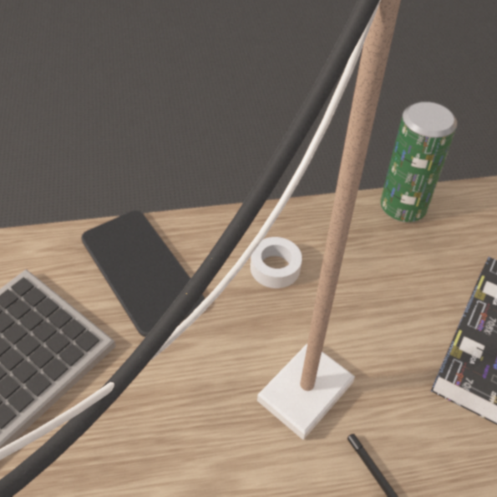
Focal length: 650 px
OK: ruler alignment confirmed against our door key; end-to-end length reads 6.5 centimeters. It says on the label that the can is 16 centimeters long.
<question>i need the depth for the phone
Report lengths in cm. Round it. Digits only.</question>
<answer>78</answer>
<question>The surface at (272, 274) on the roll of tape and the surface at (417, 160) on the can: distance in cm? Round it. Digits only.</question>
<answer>22</answer>
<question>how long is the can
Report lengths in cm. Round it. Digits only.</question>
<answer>16</answer>
